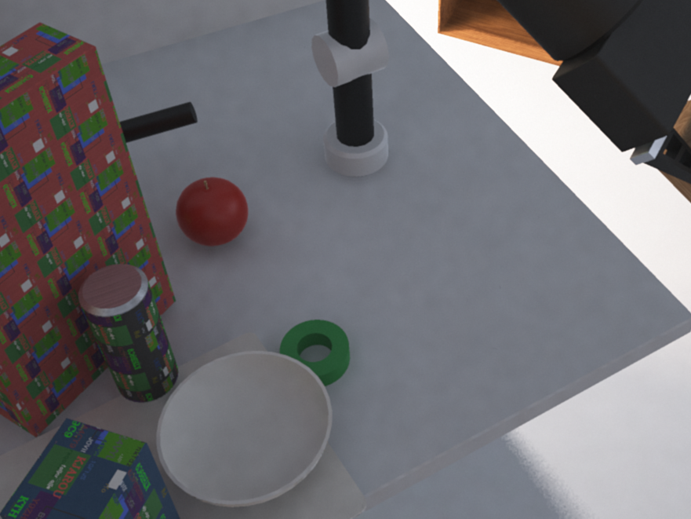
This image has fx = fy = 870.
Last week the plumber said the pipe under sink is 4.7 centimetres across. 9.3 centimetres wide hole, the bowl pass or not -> No.
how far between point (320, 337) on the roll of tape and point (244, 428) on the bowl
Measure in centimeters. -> 10.8 centimetres.
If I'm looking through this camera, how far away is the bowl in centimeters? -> 75.4 centimetres.
